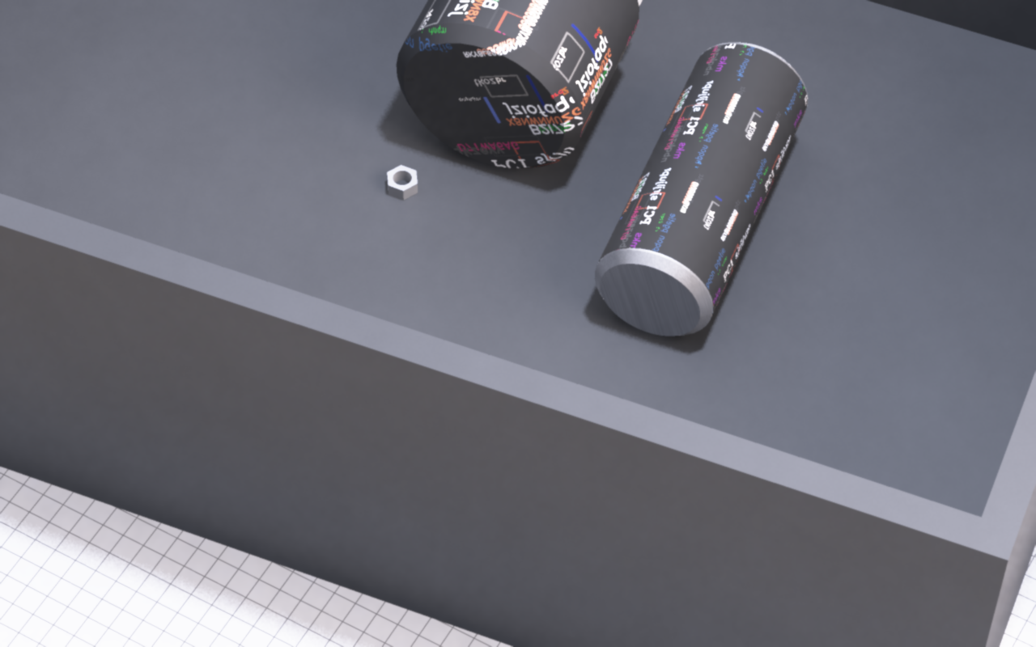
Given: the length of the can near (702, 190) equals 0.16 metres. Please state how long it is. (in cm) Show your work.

Real size ~ 16.0 cm (your figure)
So the length is 16.0 cm.
